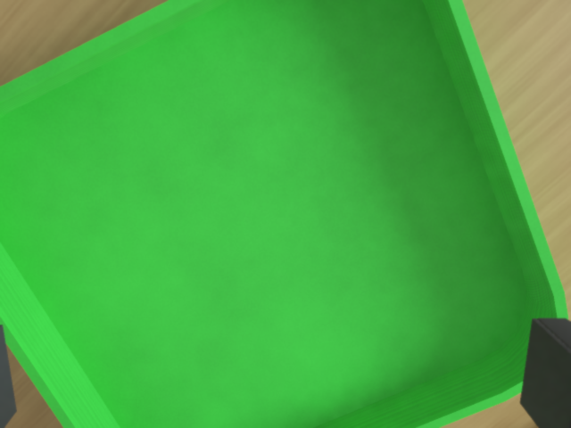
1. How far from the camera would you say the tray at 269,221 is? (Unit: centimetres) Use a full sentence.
The depth of the tray at 269,221 is 20.6 cm.
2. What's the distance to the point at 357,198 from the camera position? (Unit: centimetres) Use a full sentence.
The depth of the point at 357,198 is 20.4 cm.
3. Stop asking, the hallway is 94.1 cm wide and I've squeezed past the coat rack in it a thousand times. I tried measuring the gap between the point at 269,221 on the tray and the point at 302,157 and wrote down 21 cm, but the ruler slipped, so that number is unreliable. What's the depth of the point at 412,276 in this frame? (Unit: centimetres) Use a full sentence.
Seen from the camera, the point at 412,276 lies at a depth of 21.3 cm.
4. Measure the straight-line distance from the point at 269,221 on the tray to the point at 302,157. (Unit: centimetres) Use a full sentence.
The point at 269,221 on the tray and the point at 302,157 are 3 cm apart.
